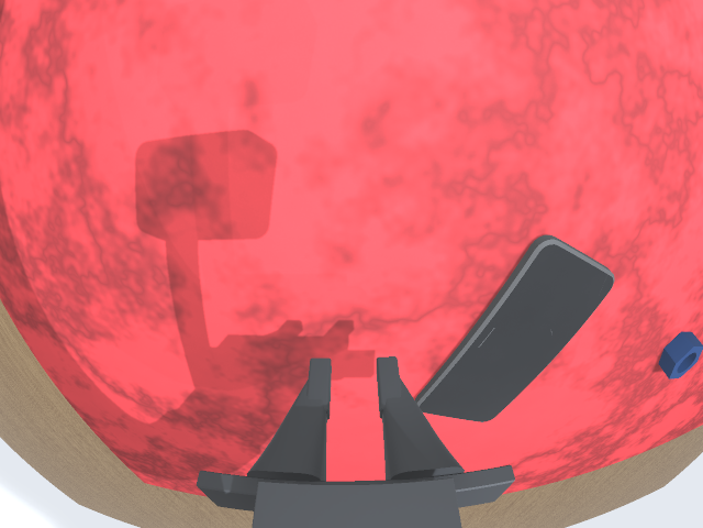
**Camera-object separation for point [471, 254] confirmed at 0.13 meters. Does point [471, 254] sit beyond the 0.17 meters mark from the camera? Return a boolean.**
False

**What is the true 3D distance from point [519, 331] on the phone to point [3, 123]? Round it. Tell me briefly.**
Straight line: 0.26 meters.

